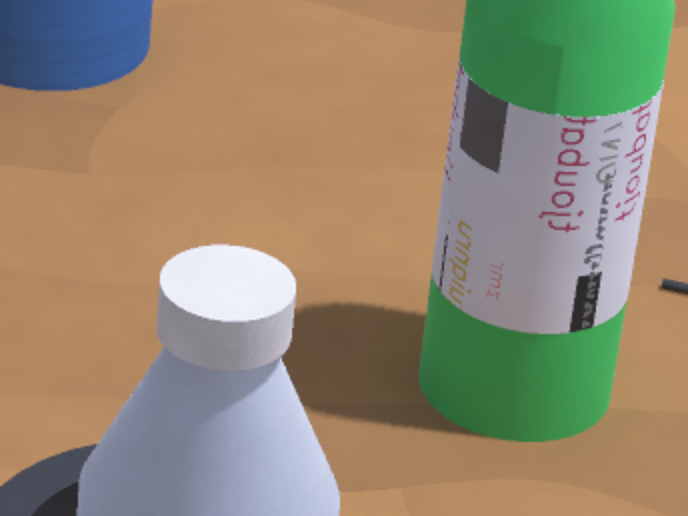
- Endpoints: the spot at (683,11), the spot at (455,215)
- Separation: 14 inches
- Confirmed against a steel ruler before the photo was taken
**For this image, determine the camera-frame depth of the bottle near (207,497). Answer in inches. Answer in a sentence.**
The camera depth at the bottle near (207,497) is 34.8 inches.

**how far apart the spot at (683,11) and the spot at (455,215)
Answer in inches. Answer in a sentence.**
A string stretched from the spot at (683,11) to the spot at (455,215) would measure 14 inches.

